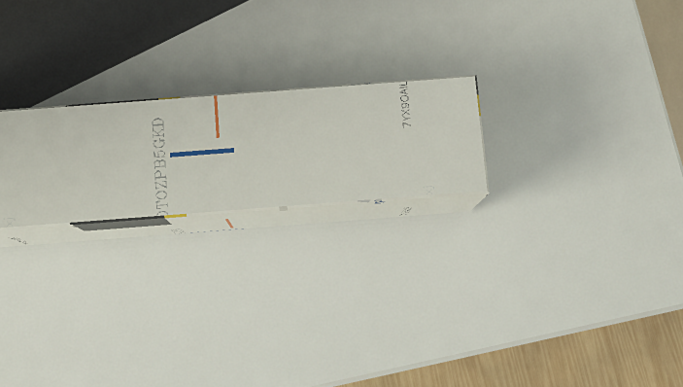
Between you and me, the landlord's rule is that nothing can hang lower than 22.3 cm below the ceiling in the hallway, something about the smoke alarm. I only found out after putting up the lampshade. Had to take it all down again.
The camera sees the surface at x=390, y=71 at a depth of 38.5 cm.
